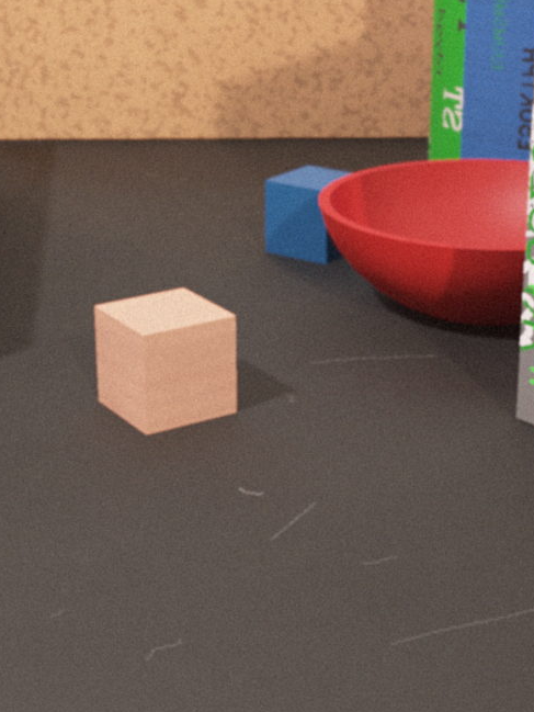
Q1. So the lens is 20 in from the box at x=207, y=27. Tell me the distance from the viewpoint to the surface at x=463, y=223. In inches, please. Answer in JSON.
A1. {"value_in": 15.3}

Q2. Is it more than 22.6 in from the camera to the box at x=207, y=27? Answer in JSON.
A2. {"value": false}

